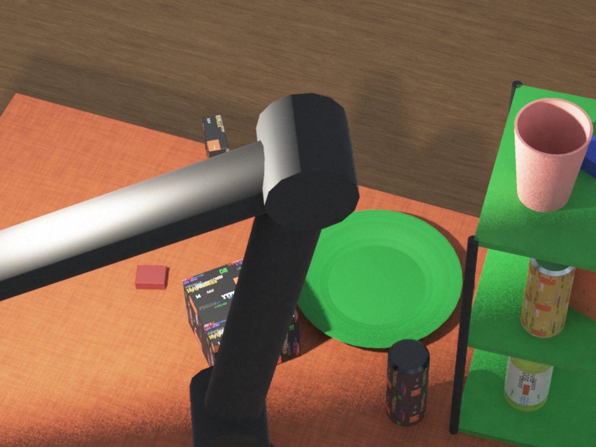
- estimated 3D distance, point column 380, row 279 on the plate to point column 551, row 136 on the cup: 0.52m
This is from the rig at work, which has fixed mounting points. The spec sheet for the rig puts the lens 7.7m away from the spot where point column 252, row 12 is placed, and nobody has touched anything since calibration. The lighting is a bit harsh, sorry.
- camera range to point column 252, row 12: 7.7m
